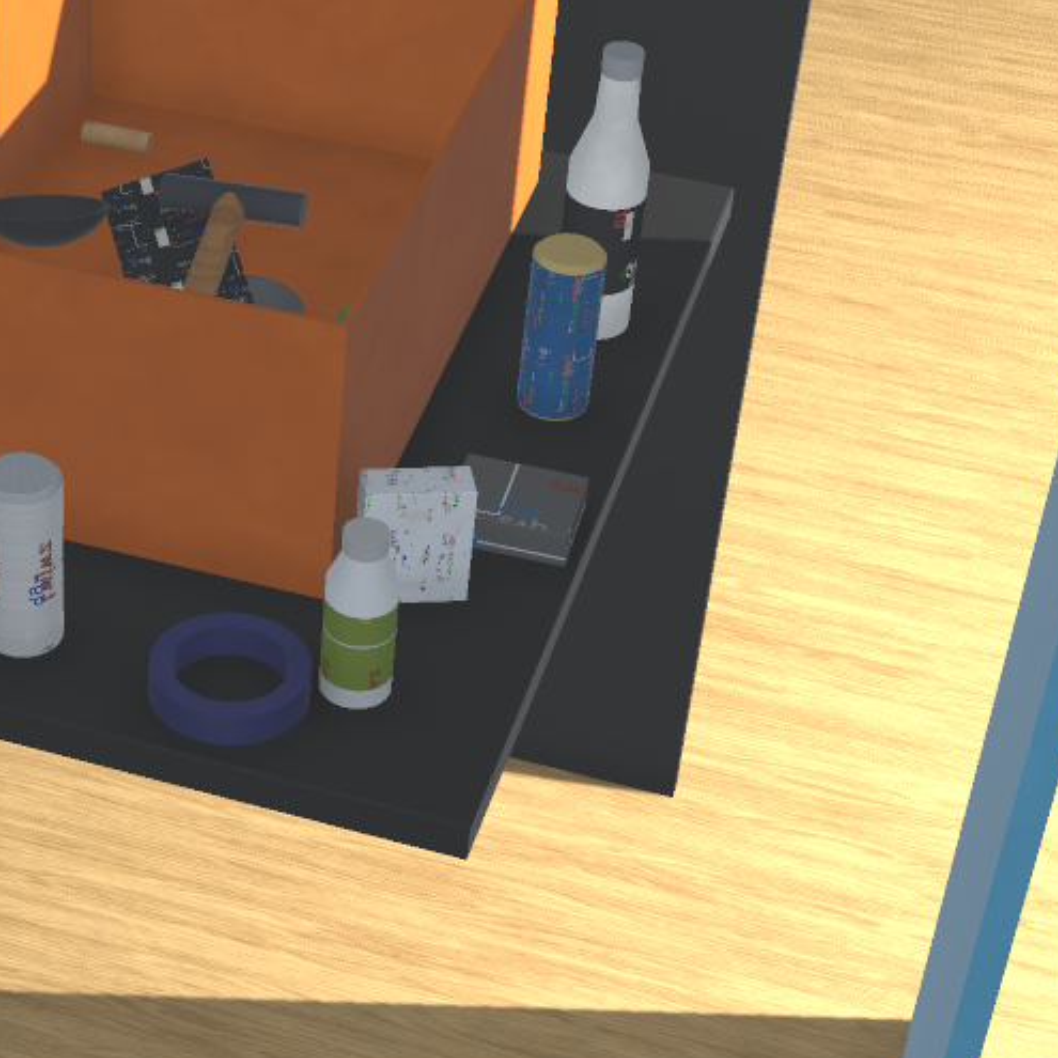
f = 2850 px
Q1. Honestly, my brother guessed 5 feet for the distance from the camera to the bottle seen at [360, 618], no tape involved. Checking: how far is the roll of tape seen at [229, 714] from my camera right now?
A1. 6 feet.

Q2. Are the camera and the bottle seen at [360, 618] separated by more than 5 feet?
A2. Yes.

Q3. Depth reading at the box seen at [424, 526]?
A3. 6 feet.

